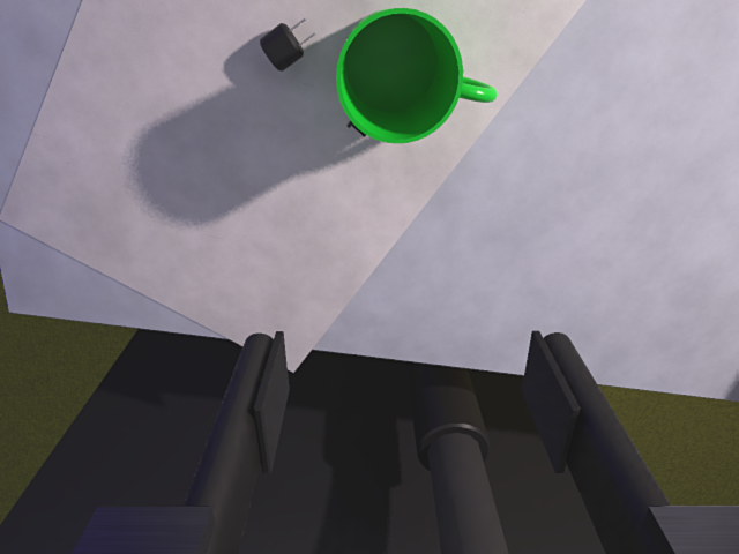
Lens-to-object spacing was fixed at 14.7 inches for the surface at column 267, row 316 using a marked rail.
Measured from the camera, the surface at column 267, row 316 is 14.7 inches away.
